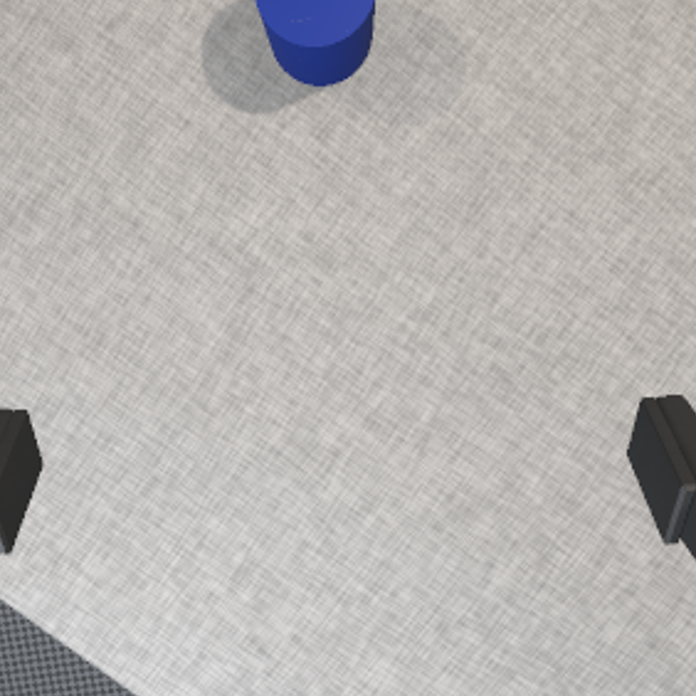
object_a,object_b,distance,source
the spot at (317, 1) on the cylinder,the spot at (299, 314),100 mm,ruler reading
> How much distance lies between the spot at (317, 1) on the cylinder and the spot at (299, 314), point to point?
From what you told me, 100 mm.
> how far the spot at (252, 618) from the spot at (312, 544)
34 mm
